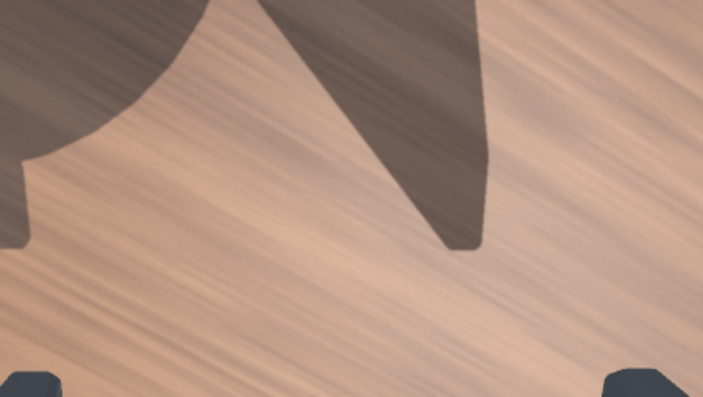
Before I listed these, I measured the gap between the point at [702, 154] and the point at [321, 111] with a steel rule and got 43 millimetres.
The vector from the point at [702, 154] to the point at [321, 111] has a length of 43 millimetres.
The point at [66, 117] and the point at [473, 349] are 56 millimetres apart.
